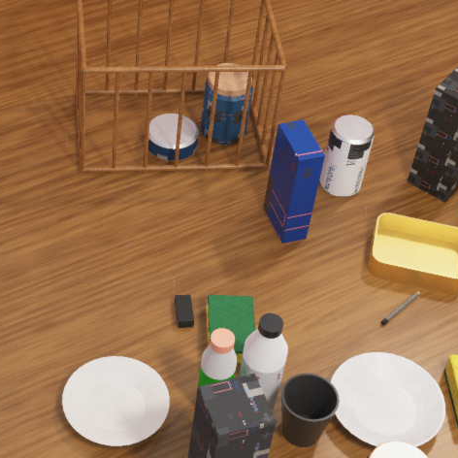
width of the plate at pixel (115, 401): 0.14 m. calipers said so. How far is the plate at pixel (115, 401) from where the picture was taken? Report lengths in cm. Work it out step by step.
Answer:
Physical size: about 14.0 cm (your figure)
Edge pixels: (62, 401), (169, 401)
Size in pixels = 169 - 62 = 107 px
Focal length: about 1110 px
Distance from the camera = focal length * physical size / size in pixels = 1110 * 14.0 / 107 = 145.2 cm
